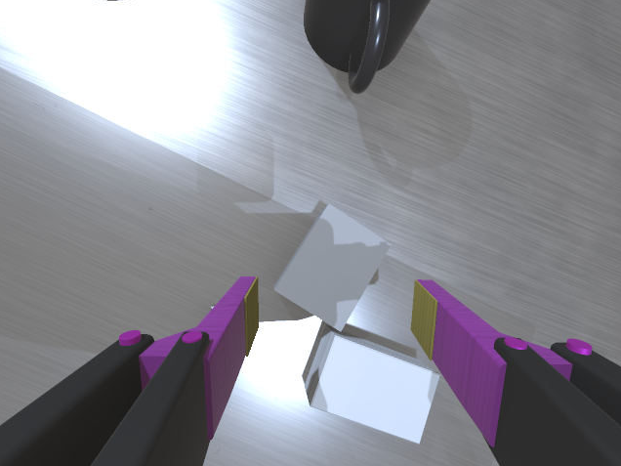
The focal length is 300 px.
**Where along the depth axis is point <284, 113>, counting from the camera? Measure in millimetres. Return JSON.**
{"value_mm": 210}

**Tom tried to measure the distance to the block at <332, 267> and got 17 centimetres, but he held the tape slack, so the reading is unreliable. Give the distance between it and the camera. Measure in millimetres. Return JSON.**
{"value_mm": 179}

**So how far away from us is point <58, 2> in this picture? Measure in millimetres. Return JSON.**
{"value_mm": 197}

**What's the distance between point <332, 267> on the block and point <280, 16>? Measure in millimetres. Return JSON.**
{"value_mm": 188}

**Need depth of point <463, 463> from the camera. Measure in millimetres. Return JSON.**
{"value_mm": 202}

